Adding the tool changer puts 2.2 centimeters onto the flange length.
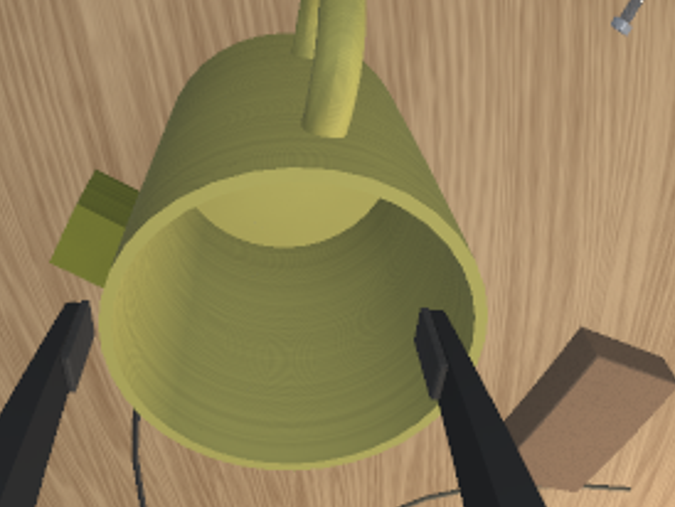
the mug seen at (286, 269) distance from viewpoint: 23.9 centimeters
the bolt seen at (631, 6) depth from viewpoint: 20.8 centimeters
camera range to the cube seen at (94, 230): 21.2 centimeters
